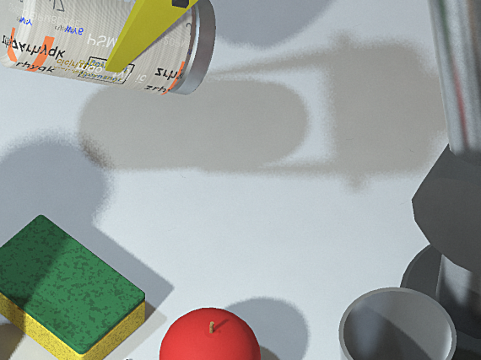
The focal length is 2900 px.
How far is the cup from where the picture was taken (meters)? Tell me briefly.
The cup is at a depth of 1.89 m.
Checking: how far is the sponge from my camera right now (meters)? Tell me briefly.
Measured from the camera, the sponge is 1.94 m away.
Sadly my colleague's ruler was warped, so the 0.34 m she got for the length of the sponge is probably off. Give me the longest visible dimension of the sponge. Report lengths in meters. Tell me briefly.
The longest visible dimension of the sponge is 0.1 m.
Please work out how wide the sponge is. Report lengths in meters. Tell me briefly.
The width of the sponge is 0.07 m.
